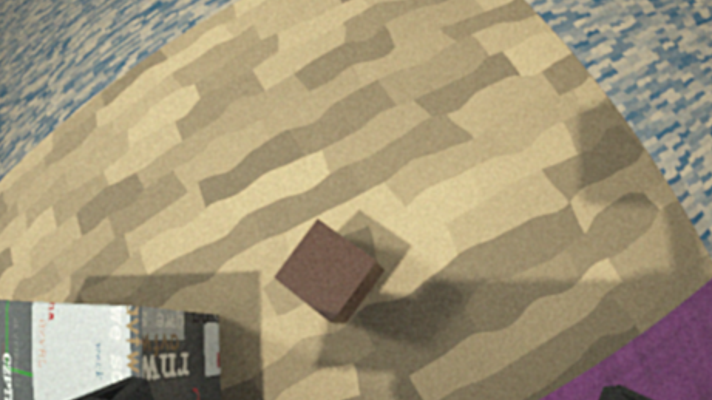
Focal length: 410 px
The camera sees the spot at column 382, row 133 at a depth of 18.4 cm.
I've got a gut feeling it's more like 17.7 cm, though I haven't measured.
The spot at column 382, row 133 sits 18.4 cm from the camera.
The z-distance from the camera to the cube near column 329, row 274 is 14.2 cm.
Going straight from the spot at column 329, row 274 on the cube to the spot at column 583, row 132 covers 12.9 cm.
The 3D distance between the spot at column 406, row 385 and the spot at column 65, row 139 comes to 25 cm.
